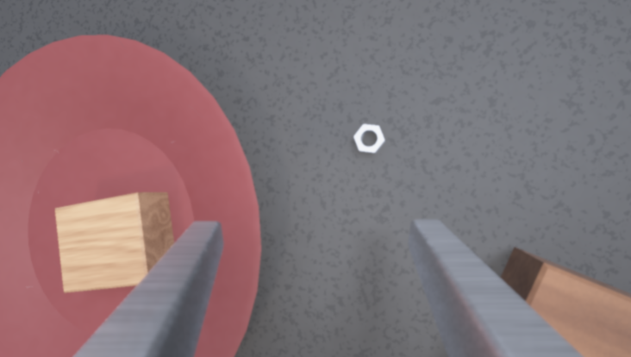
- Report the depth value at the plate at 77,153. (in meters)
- 0.167 m
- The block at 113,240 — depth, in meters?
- 0.137 m
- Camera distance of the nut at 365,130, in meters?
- 0.133 m
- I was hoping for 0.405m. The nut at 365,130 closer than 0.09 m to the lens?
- no
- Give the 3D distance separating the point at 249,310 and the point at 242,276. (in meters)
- 0.012 m
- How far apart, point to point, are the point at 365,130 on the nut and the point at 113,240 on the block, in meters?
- 0.106 m
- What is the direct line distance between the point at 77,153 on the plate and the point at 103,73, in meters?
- 0.043 m
